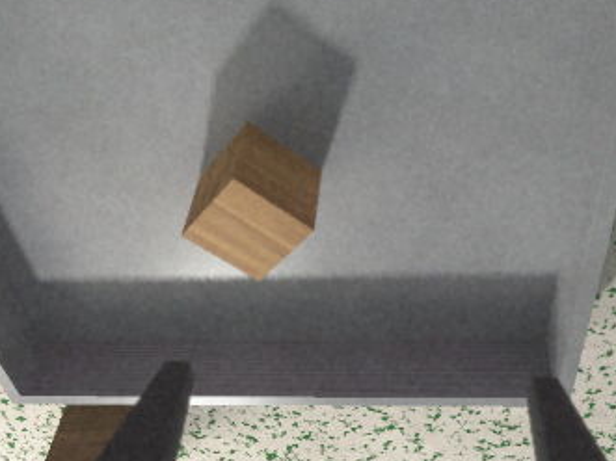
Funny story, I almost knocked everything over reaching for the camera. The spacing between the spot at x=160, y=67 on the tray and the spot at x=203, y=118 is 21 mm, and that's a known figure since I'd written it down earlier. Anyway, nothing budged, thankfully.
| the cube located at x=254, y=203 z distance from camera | 234 mm |
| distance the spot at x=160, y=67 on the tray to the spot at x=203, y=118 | 21 mm |
